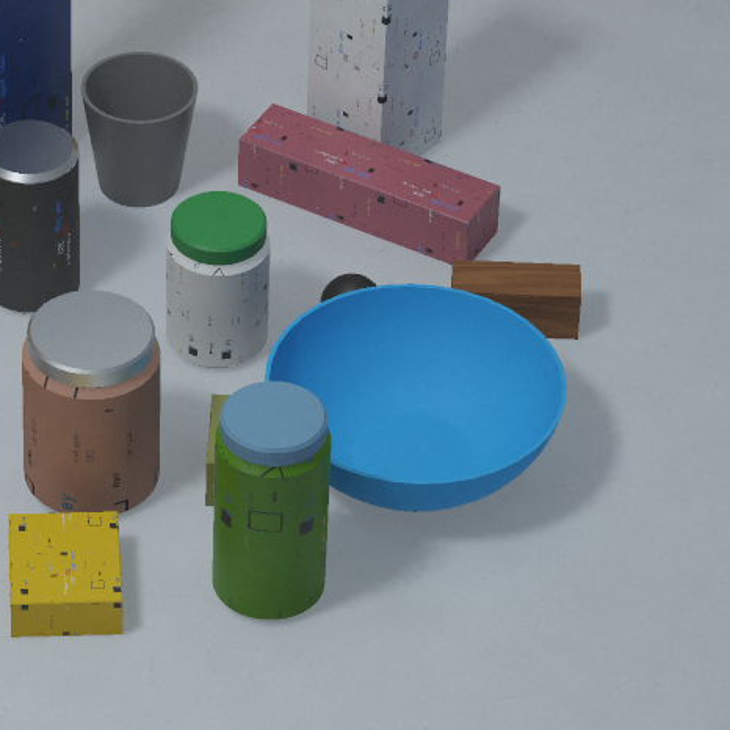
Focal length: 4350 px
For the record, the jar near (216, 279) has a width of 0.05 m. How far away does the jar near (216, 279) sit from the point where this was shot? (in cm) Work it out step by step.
Real size = 5.0 cm, as given
Opposite edges: (166, 279), (268, 279)
Size in pixels = 268 - 166 = 102 px
Depth = focal length * real size / size in pixels = 4350 * 5.0 / 102 = 213.2 cm
